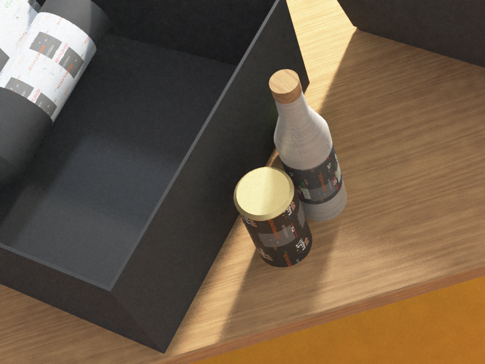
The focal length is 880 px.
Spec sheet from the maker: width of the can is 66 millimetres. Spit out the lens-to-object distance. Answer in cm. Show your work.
True size ~ 6.6 cm (your figure)
Endpoints: (247, 230), (301, 204)
Size in pixels = sqrt((301 - 247)**2 + (230 - 204)**2) = 60 px
Depth = focal length * true size / size in pixels = 880 * 6.6 / 60 = 96.8 cm
